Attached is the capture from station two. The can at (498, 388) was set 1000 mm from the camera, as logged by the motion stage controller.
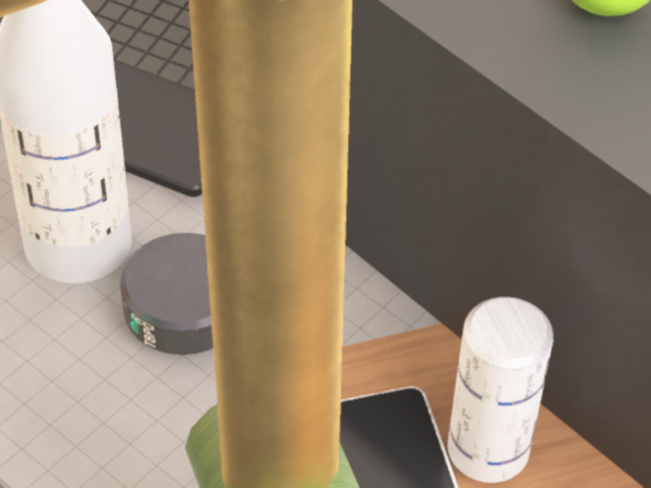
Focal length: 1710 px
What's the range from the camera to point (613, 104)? 960 mm.
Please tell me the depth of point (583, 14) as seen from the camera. 1007 mm.
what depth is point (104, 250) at 1167 mm.
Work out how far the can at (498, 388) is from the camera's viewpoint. 1000 mm.
